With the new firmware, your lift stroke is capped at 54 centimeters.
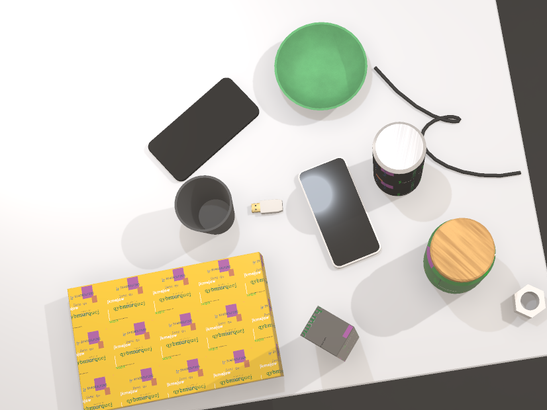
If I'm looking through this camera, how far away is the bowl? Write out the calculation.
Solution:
Actual size: about 12.6 cm
Edges: (276, 77), (365, 55)
Apparent size = sqrt((365 - 276)^2 + (77 - 55)^2) = 92 px
Focal length: about 780 px
Distance = focal length * actual size / apparent size = 780 * 12.6 / 92 = 106.8 cm
